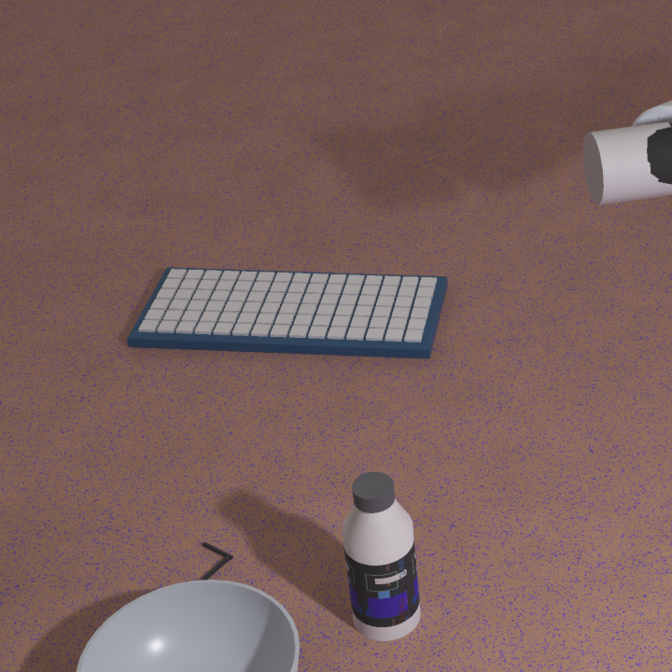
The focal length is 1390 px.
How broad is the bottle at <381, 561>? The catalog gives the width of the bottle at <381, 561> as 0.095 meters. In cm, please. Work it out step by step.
True size: about 9.5 cm, as given
No estimate is needed, so the answer is 9.5 cm.
